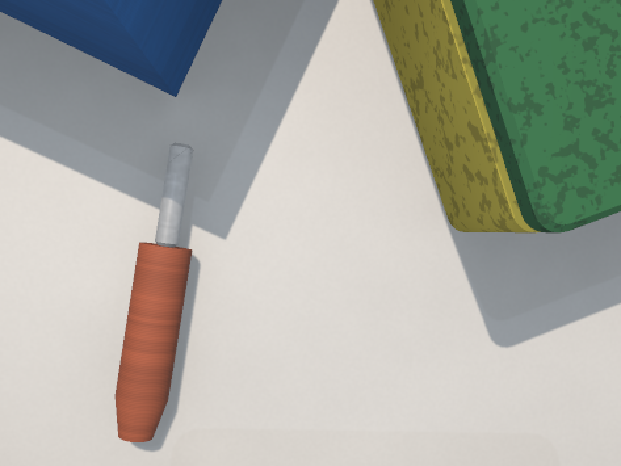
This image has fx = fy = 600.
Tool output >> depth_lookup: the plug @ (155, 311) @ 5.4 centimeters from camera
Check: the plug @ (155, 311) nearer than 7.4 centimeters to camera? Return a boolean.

true

